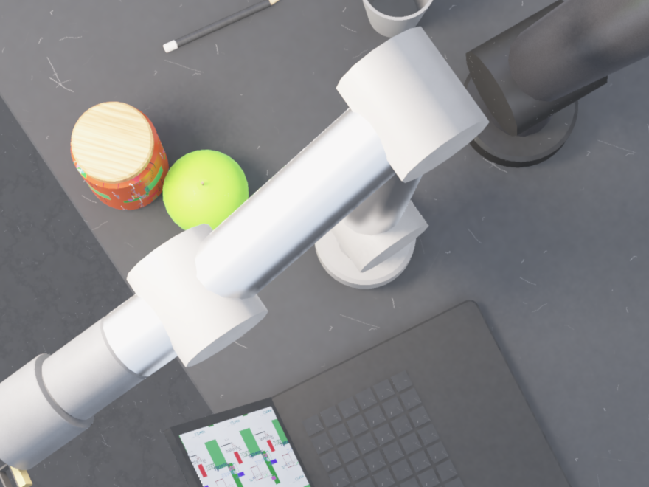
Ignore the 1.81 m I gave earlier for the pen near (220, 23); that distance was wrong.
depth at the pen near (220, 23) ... 1.64 m
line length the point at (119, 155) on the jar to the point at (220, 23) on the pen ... 0.22 m
